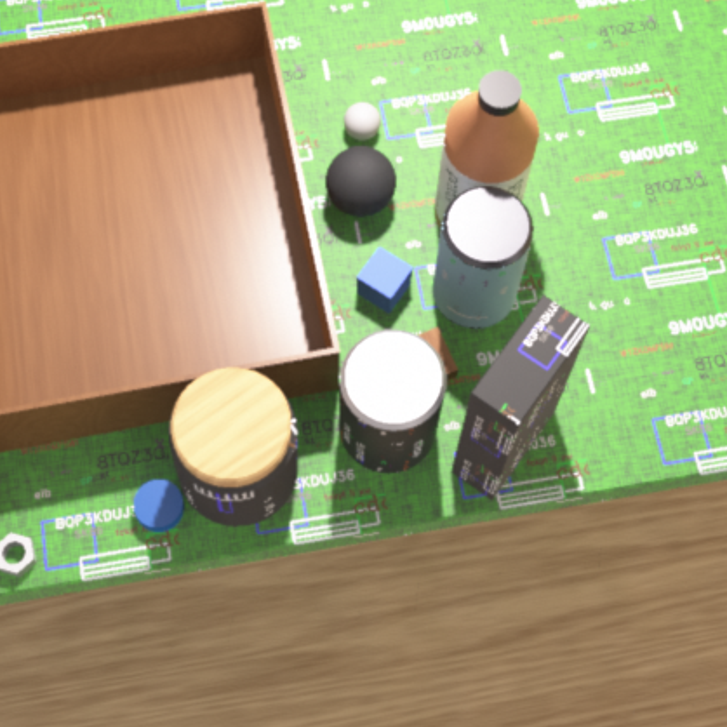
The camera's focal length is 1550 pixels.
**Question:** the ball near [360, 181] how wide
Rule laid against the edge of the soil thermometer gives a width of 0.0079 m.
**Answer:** ~0.054 m

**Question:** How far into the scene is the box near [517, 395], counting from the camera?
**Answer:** ~0.997 m

